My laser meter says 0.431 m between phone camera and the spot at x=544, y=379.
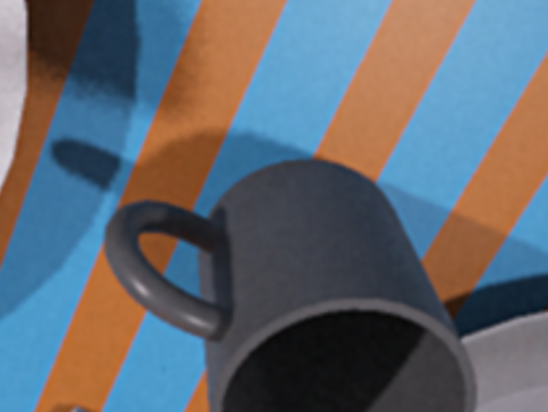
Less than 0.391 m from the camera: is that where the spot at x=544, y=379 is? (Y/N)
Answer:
N
